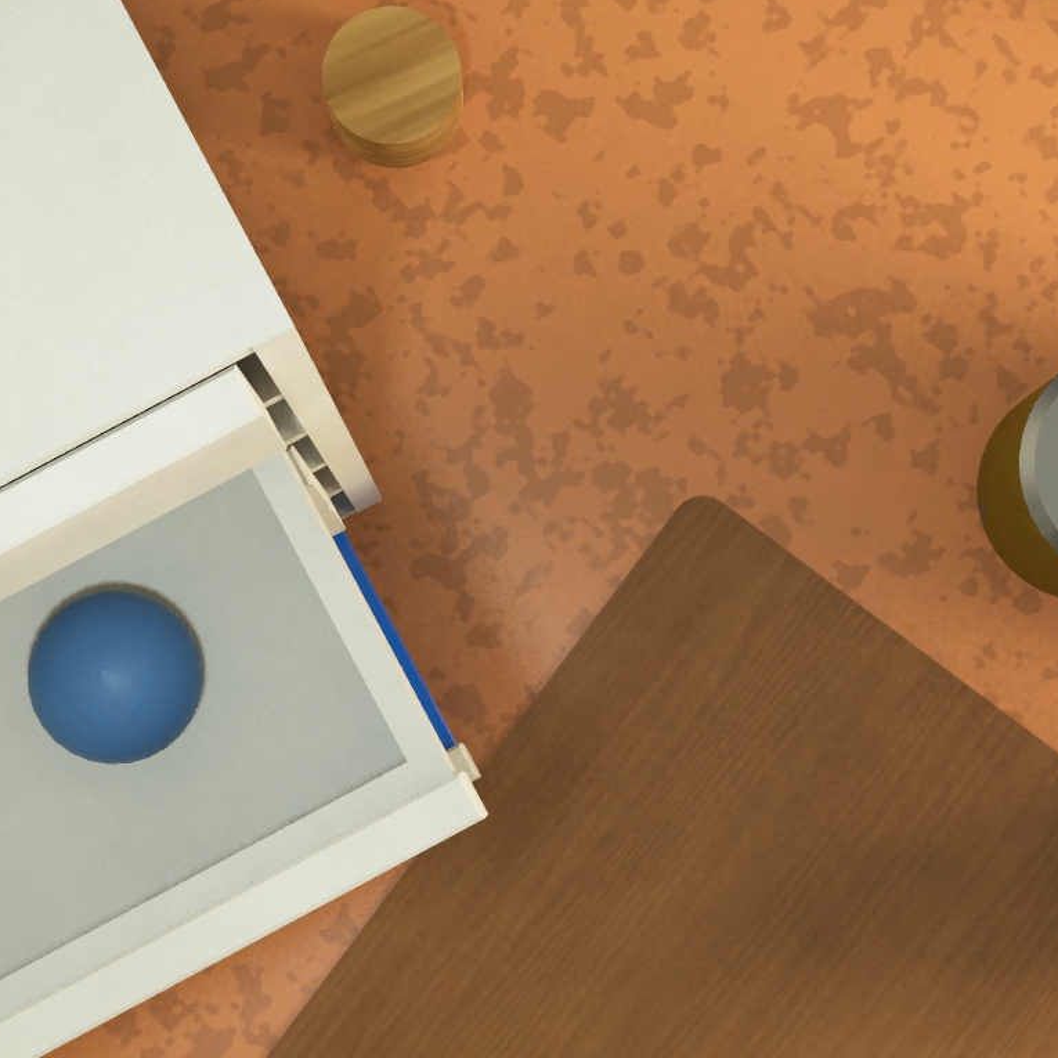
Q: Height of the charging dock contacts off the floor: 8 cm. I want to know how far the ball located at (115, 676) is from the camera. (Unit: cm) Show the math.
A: Actual size ≈ 4.2 cm
Opposite edges: (28, 677), (202, 677)
Size in pixels = 202 − 28 = 174 px
Focal length ≈ 3580 px
Distance = focal length × actual size / size in pixels = 3580 × 4.2 / 174 = 86.4 cm
